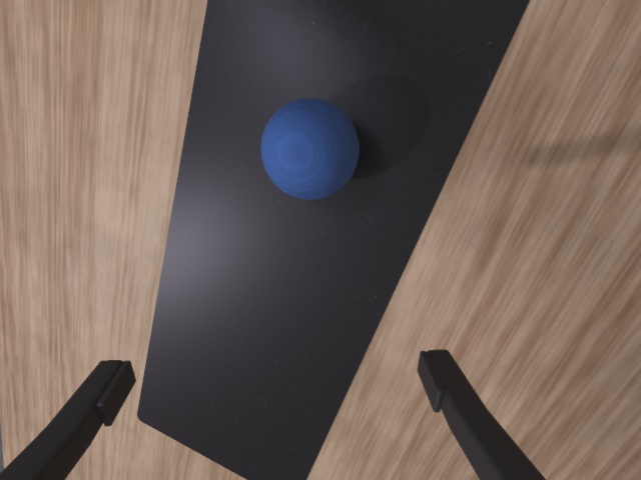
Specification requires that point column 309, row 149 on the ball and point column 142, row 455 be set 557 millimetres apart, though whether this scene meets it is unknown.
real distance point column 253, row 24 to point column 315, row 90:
67 millimetres
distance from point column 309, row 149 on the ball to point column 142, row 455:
461 millimetres
